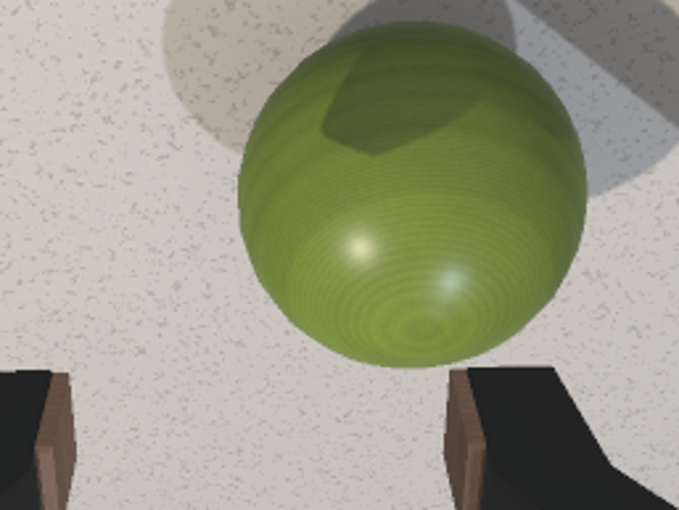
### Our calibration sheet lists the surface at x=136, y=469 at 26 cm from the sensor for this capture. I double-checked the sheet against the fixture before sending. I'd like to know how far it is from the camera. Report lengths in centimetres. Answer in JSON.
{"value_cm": 26}

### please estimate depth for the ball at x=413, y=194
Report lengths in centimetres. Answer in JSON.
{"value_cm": 15}

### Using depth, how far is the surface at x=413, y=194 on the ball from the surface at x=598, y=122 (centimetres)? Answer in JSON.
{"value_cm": 5.6}

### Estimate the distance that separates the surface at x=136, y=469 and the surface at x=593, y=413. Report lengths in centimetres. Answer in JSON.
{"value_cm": 9.2}

